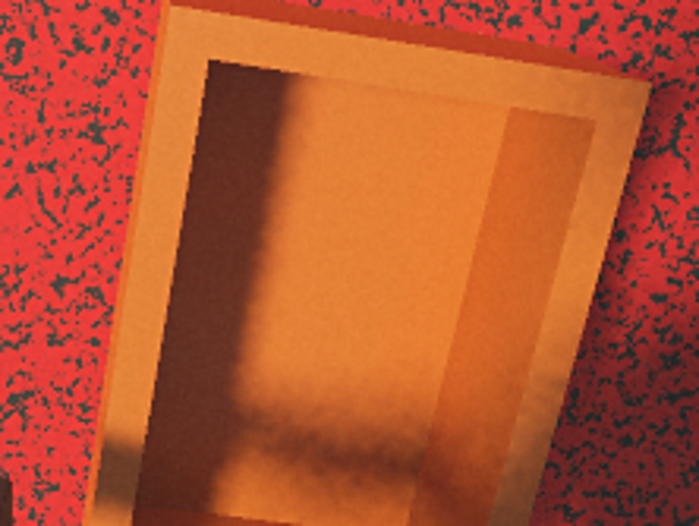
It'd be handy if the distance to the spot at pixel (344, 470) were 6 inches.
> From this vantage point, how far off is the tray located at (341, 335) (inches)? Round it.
8 inches.
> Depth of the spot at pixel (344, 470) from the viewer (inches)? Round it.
8 inches.
